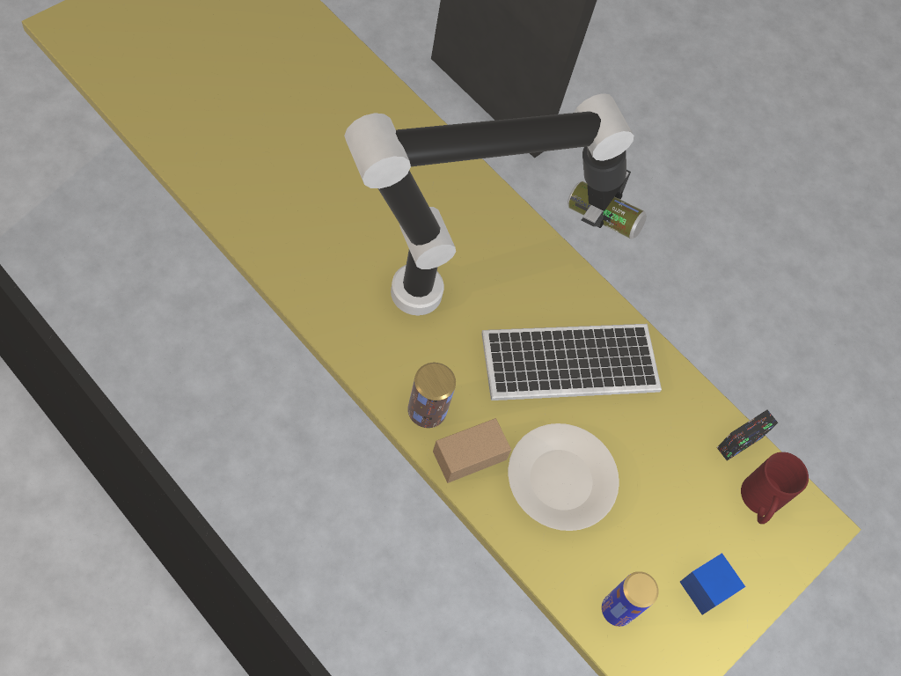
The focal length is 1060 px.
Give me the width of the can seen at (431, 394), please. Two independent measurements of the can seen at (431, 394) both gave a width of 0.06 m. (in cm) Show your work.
Actual size ≈ 6.0 cm (your figure)
So the width is 6.0 cm.
